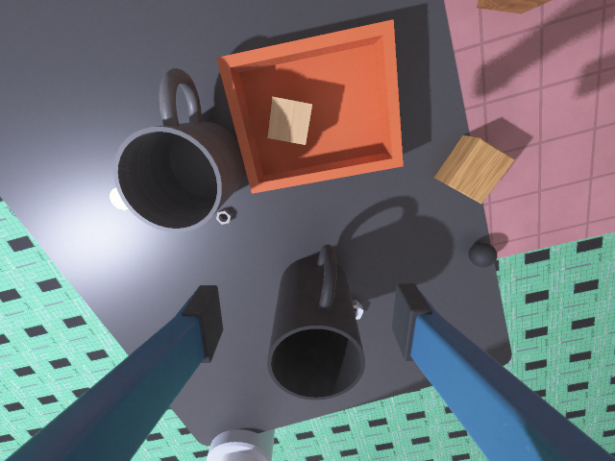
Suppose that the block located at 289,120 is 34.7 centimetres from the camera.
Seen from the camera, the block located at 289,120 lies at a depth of 34.7 centimetres.
